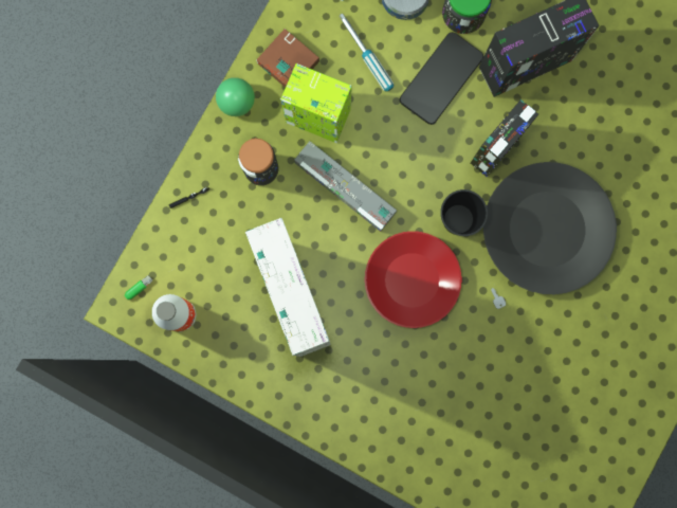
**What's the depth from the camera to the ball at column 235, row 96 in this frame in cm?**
179 cm.

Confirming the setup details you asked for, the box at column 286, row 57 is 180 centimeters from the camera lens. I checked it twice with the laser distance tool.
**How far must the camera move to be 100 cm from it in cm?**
80 cm.

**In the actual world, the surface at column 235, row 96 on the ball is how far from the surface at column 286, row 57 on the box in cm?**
12 cm.

